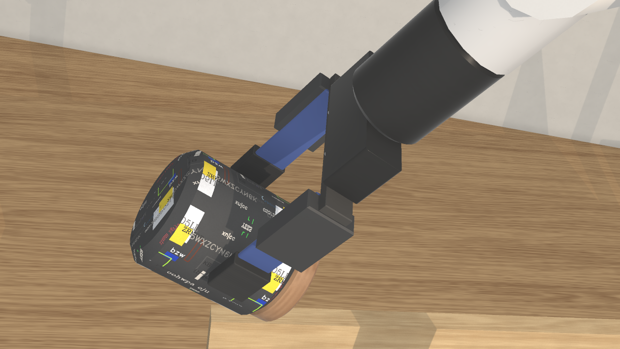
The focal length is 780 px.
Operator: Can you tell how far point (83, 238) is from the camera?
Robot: 246.6 cm
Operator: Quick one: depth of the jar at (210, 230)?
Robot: 46 cm
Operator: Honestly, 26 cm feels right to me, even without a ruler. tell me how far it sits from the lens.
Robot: 46 cm
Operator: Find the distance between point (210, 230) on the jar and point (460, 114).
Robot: 325.3 cm
